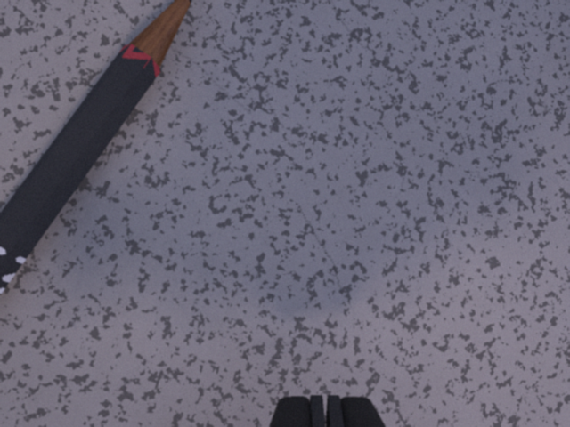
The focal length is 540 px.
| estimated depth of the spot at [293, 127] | 13.1 centimetres. |
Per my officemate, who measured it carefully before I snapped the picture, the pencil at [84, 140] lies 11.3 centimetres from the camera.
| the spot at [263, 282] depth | 12.6 centimetres. |
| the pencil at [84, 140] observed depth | 11.3 centimetres. |
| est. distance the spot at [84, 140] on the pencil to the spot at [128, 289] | 3.4 centimetres. |
